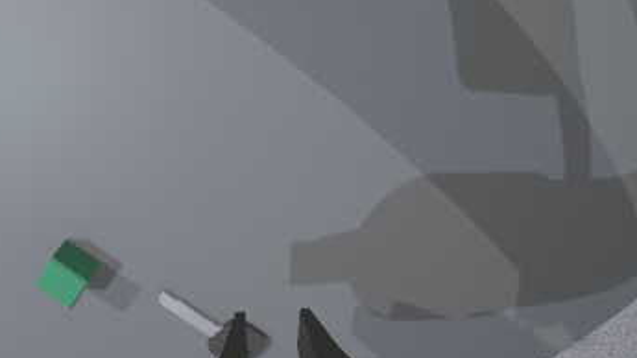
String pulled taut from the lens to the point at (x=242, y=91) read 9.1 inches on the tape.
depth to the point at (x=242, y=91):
9.1 inches.
